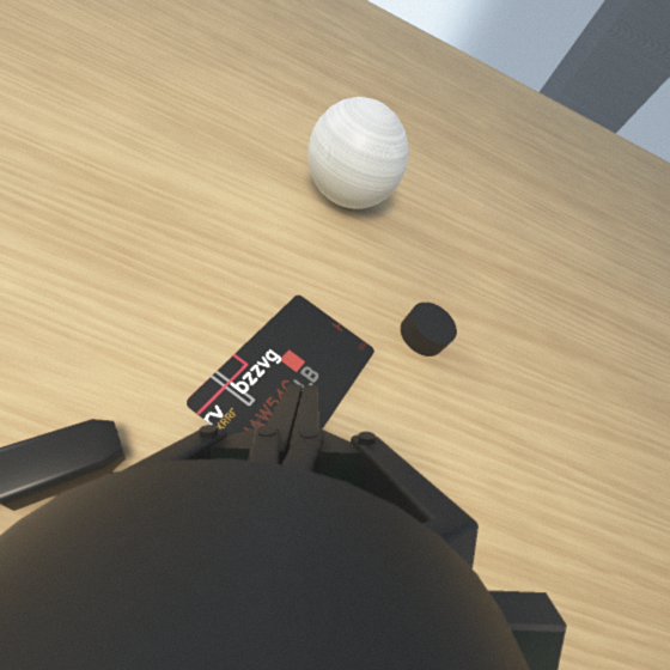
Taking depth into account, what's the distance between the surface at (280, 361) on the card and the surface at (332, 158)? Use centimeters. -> about 13cm
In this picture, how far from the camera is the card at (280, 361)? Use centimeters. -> about 17.9cm
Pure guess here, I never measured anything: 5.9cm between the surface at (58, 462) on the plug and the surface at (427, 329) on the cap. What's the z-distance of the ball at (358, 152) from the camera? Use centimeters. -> about 21.7cm
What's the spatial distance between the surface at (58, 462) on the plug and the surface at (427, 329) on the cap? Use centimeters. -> about 17.1cm
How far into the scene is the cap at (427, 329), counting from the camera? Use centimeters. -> about 20.6cm
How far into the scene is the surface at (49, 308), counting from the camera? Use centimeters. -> about 15.8cm
